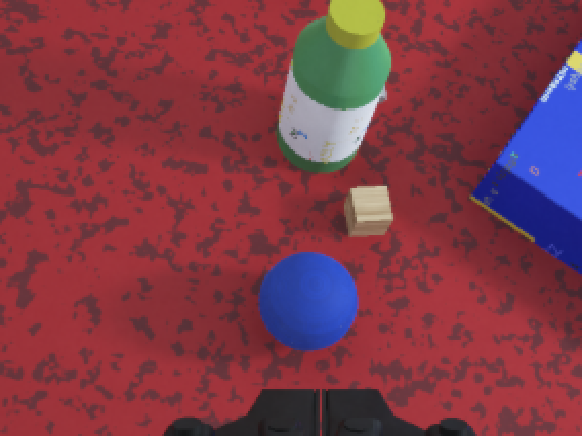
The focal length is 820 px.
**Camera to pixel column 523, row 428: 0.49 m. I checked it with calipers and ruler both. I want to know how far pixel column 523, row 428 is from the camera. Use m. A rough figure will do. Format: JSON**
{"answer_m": 0.49}

